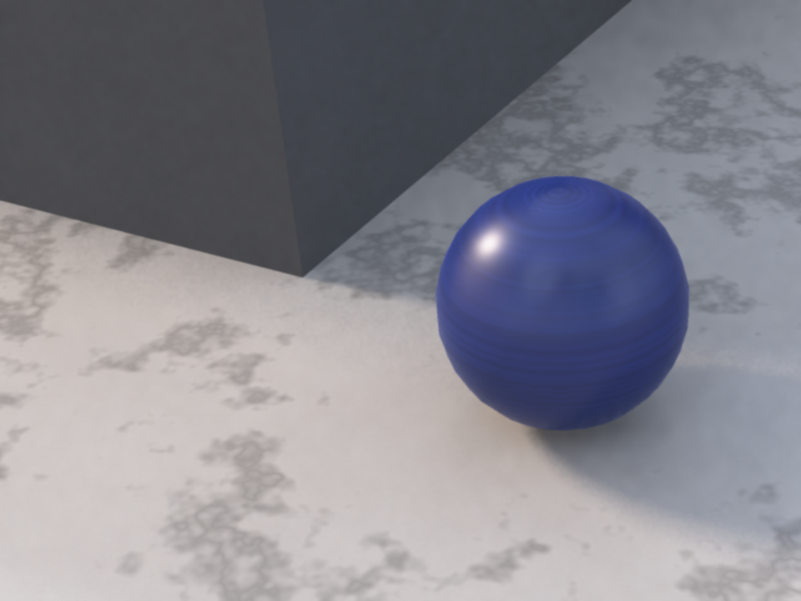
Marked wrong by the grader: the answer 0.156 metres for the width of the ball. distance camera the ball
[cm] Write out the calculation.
Real size ≈ 4.1 cm
Edges: (436, 303), (688, 303)
Apparent size = 688 - 436 = 252 px
Focal length ≈ 1500 px
Depth = focal length · real size / apparent size = 1500 · 4.1 / 252 = 24.4 cm
